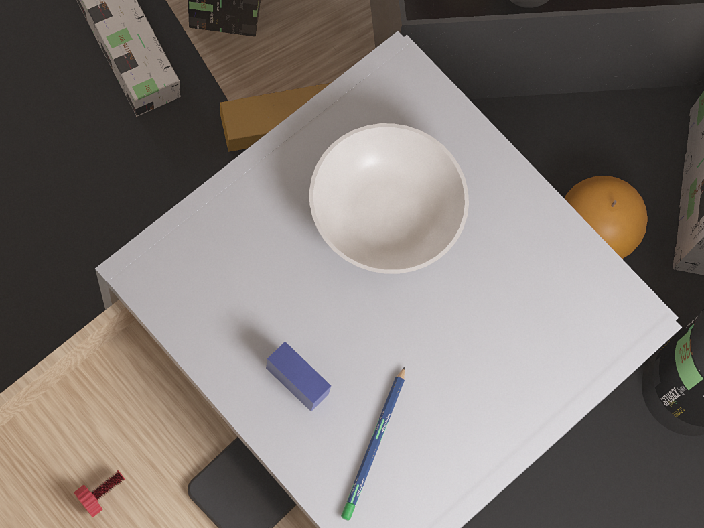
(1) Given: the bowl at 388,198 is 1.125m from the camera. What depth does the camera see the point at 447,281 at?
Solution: 1.114m
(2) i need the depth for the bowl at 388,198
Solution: 1.125m
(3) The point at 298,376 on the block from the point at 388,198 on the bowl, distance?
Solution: 0.157m
